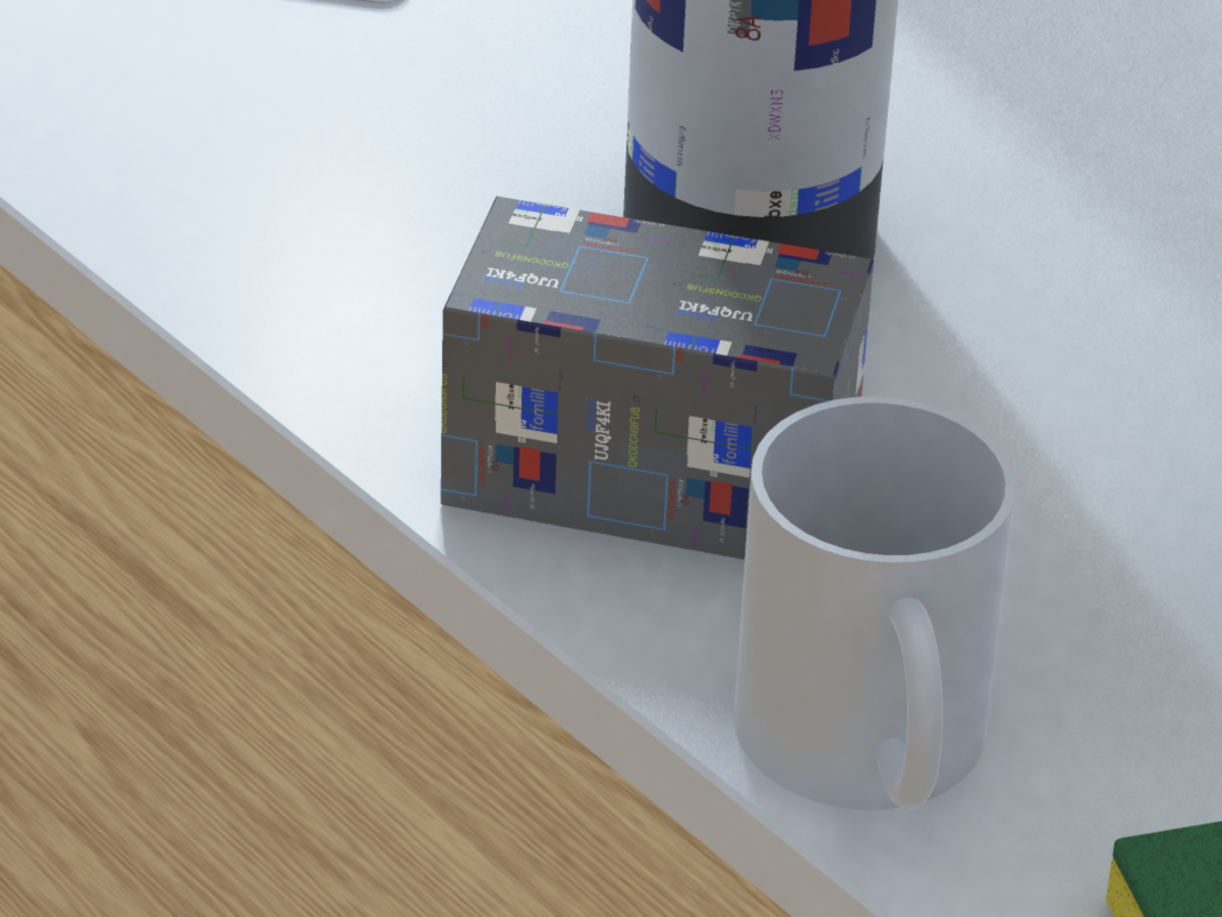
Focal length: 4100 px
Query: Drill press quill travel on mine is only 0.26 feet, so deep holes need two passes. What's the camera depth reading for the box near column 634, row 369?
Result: approx. 4.1 feet
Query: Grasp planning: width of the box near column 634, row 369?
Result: approx. 0.4 feet
